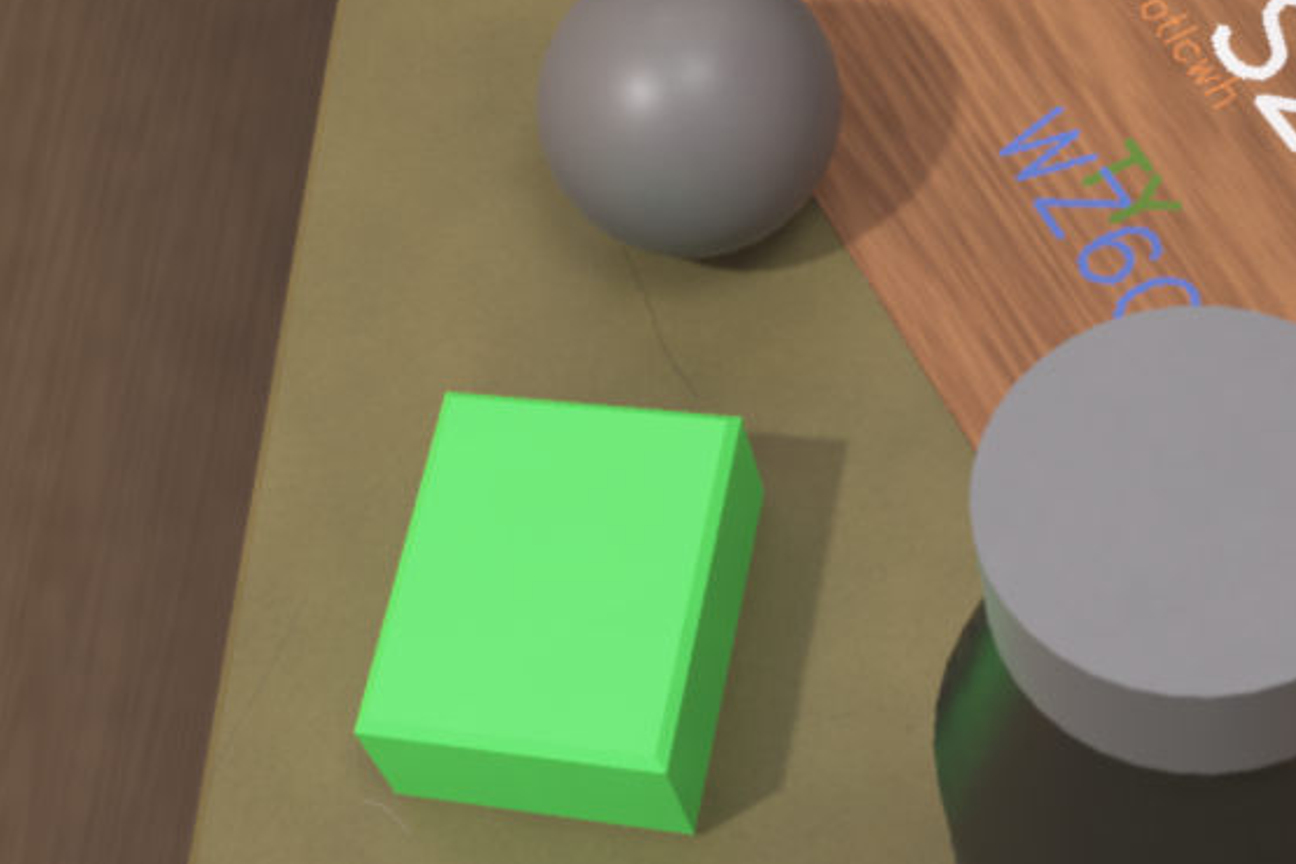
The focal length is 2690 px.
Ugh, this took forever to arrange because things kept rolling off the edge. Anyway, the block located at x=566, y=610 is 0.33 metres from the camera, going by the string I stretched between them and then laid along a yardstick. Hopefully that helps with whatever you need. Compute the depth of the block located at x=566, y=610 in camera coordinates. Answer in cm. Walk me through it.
Depth = 33.0 cm (given)
No estimate is needed, so the answer is 33.0 cm.
